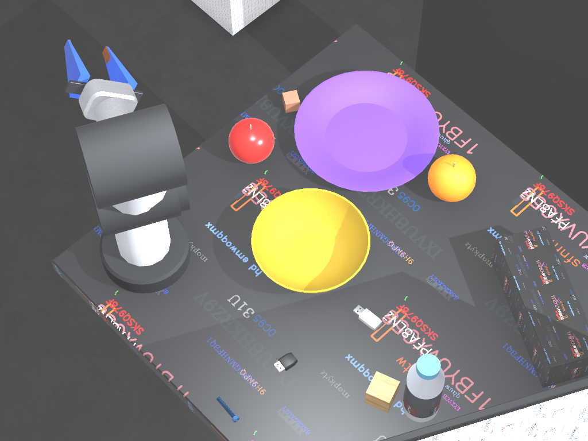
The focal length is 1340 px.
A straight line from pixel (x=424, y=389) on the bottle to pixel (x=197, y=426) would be 0.89 meters long.
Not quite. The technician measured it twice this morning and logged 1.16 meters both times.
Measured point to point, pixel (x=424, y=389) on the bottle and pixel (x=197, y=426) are 1.16 meters apart.
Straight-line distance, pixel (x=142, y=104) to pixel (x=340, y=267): 1.42 meters.
